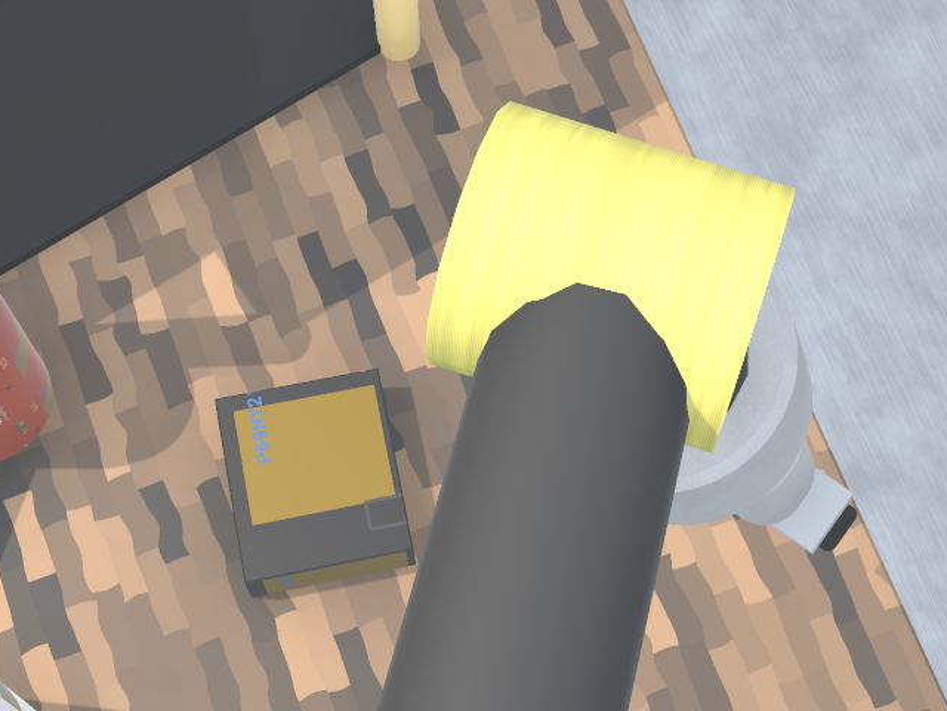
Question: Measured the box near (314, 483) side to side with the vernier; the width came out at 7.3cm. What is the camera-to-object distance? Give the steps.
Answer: Real size = 7.3 cm, as given
Edges: (231, 498), (397, 466)
Size in pixels = sqrt((397 - 231)^2 + (498 - 466)^2) = 169 px
Focal length ≈ 1920 px
Depth = focal length * real size / size in pixels = 1920 * 7.3 / 169 = 82.9 cm
